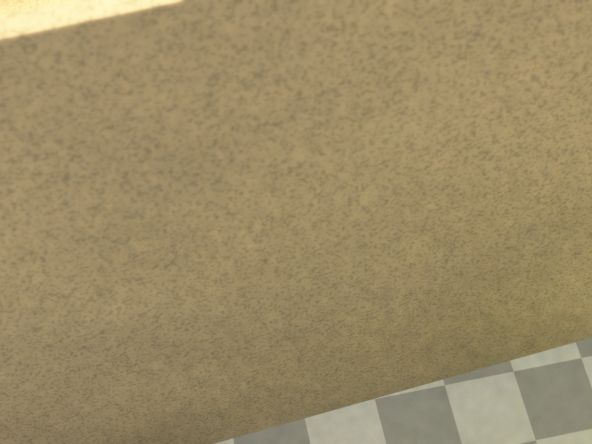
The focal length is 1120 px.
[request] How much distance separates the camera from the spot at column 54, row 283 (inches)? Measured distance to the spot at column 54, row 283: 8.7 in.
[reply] 8.7
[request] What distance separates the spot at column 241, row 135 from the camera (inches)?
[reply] 7.6
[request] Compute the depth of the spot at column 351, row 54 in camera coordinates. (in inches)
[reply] 7.1
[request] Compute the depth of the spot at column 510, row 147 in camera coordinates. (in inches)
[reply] 9
